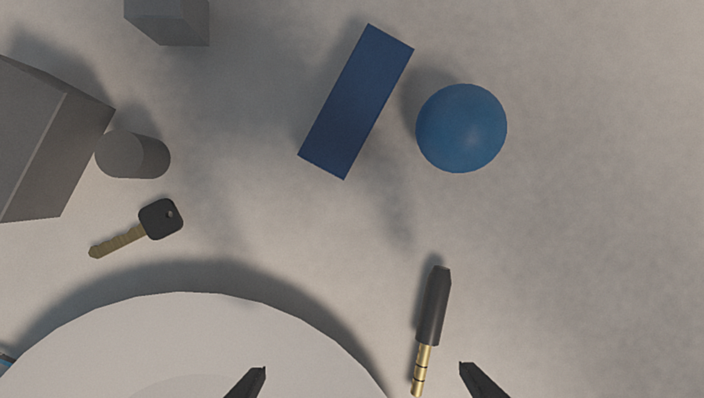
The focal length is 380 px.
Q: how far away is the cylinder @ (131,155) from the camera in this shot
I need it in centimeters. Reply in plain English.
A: 17.6 centimetres or so.
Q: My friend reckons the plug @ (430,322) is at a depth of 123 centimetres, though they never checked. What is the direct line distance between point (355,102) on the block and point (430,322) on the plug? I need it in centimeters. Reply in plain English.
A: ~11.7 centimetres
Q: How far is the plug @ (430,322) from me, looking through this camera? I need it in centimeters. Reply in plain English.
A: It's roughly 19.8 centimetres from the lens.
